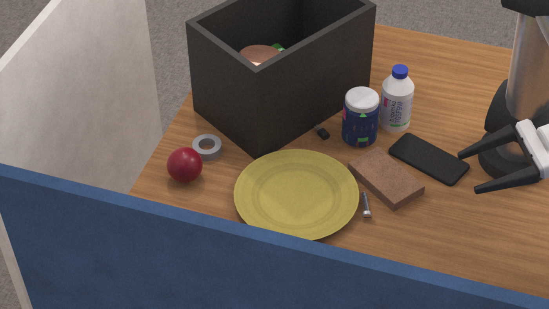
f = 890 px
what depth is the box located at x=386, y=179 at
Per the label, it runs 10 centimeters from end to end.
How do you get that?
True span = 10.0 cm (given)
Edges: (360, 155), (411, 201)
Apparent span = sqrt((411 - 360)^2 + (201 - 155)^2) = 69 px
Distance = focal length * true span / apparent span = 890 * 10.0 / 69 = 129.0 cm
